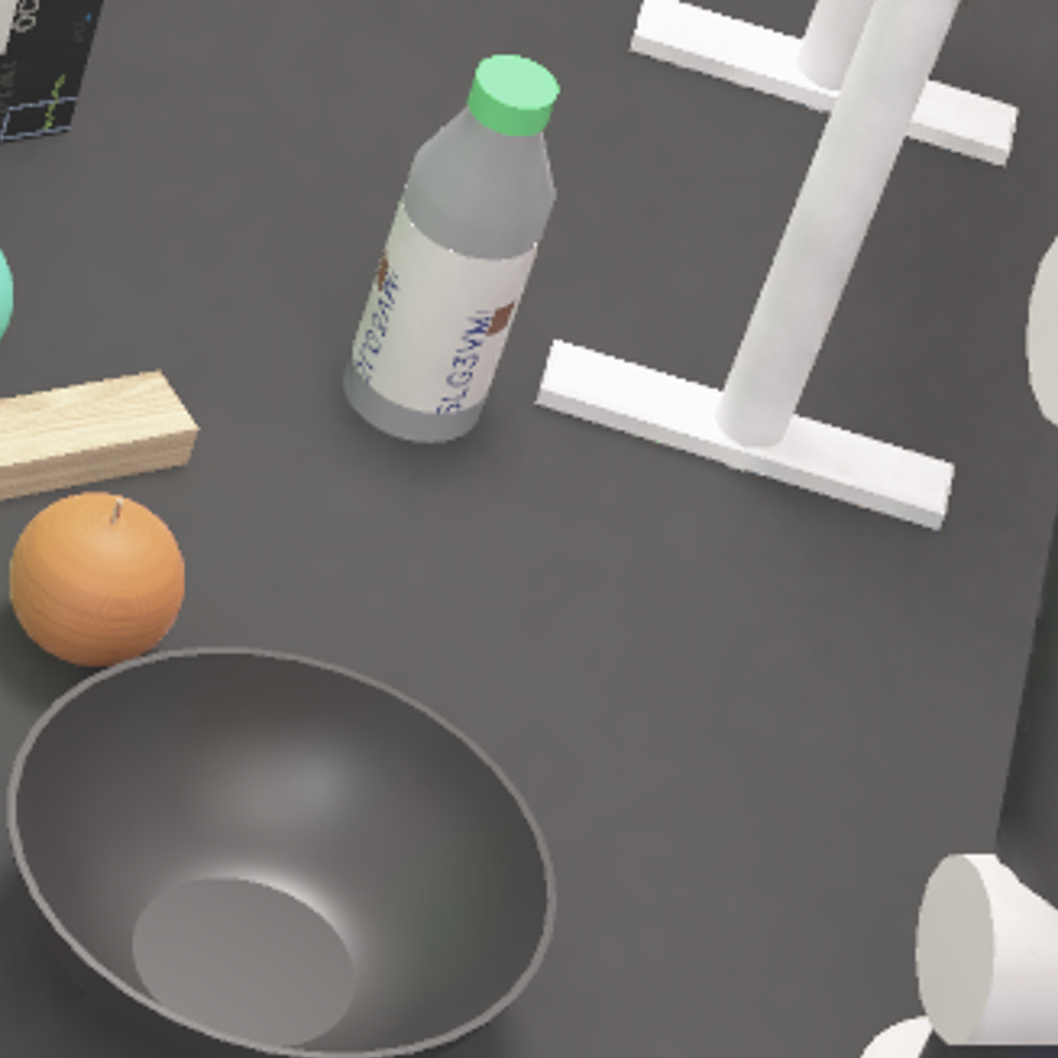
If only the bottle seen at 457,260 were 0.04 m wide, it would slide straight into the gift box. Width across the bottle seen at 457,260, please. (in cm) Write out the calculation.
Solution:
Distance from the camera: about 211.2 cm
Endpoints: (392, 225), (528, 270)
Size in the image = sqrt((528 - 392)^2 + (270 - 225)^2) = 143 px
Focal length: about 5770 px
Real size = distance from the camera * size in the image / focal length = 211.2 * 143 / 5770 = 5.2 cm
